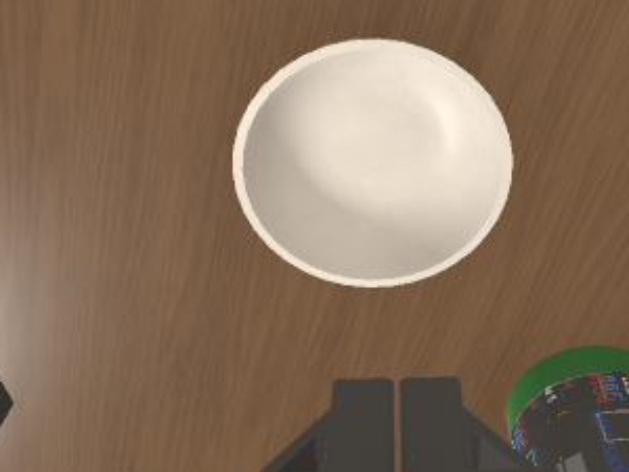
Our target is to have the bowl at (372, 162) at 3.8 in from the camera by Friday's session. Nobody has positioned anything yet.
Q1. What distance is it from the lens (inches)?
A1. ~9.8 in

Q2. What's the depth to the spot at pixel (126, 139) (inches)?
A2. ~10.1 in

